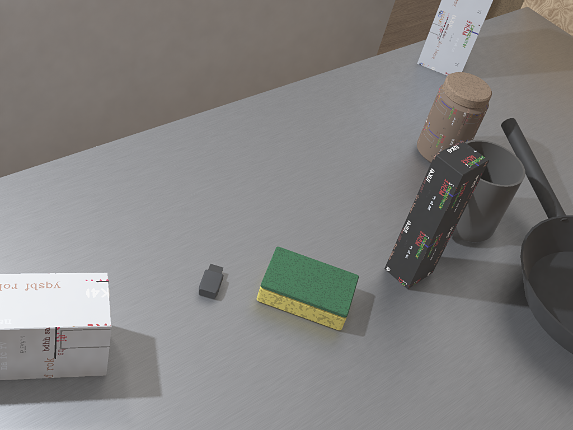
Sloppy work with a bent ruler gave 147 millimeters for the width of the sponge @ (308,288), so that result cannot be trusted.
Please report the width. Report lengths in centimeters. Somewhere near 6.9 centimetres.
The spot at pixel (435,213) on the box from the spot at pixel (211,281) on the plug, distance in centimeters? Around 25.7 centimetres, point to point.
